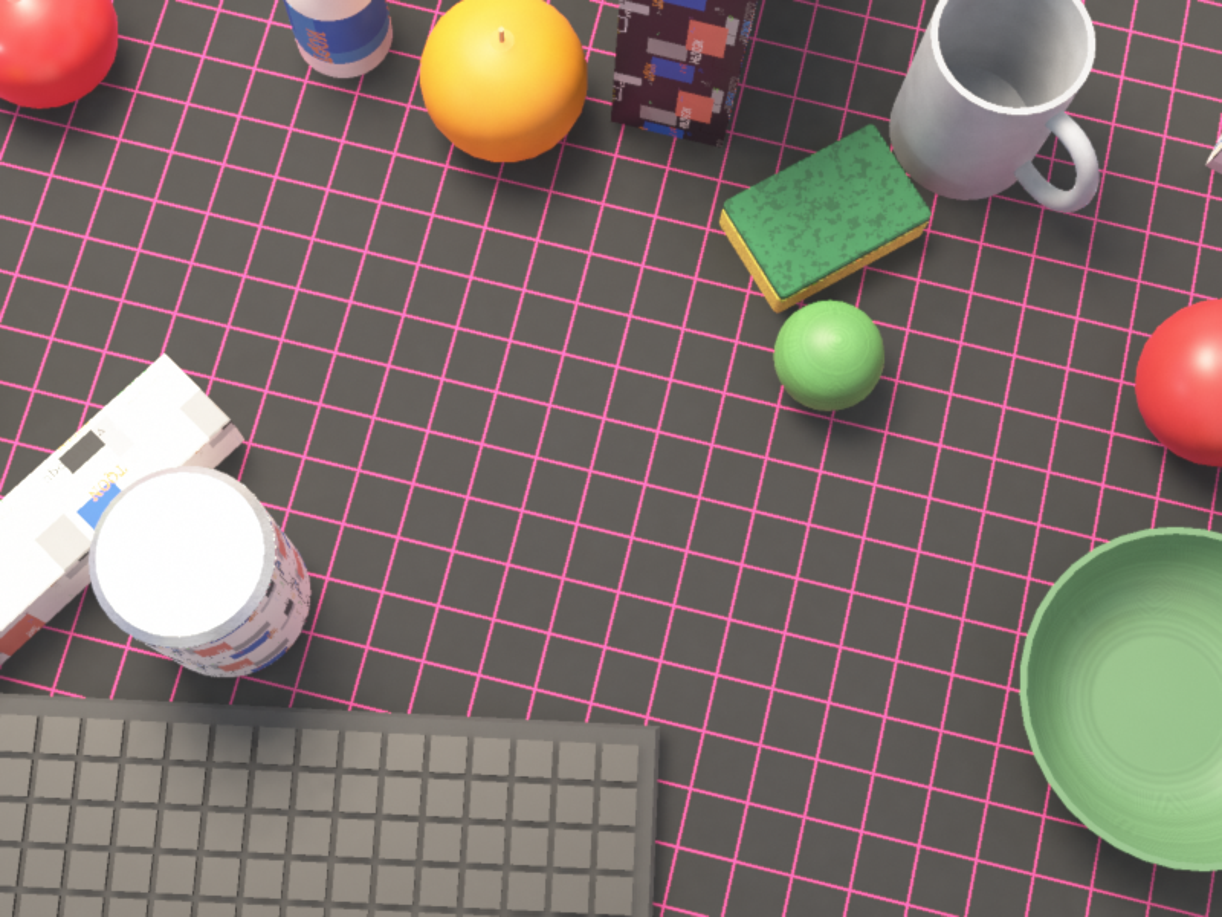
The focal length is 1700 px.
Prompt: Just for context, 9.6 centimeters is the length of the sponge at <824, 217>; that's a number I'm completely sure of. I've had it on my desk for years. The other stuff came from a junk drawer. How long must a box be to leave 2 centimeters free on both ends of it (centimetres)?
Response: 13.6 centimeters

